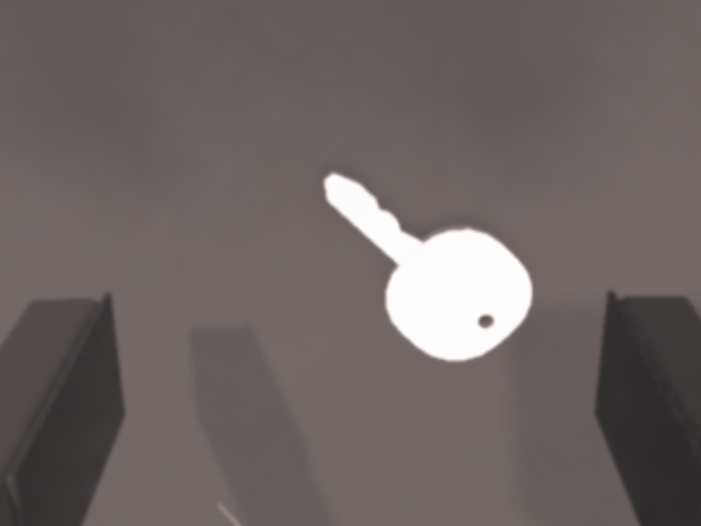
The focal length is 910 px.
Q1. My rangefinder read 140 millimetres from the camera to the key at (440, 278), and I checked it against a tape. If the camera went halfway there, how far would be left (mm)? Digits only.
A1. 70

